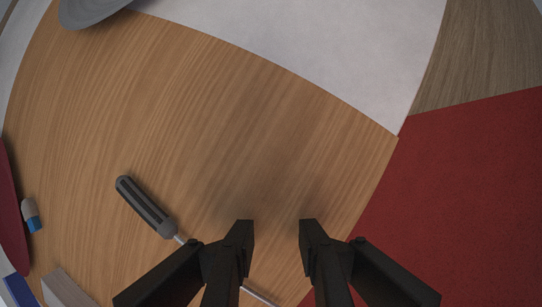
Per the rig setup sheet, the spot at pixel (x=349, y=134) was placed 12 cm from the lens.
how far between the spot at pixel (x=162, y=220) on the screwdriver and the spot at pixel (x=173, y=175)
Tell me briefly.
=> 2.9 cm
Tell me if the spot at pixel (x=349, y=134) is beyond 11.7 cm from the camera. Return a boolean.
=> True
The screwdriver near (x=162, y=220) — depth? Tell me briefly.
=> The depth is 11 cm.
